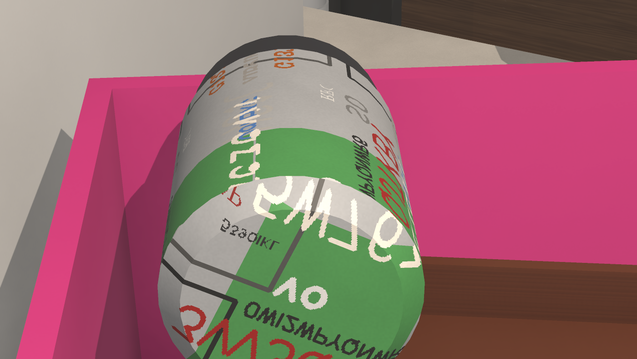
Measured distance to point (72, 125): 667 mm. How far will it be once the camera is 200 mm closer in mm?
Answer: 467
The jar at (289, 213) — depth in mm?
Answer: 427
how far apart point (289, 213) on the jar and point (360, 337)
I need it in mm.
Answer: 56
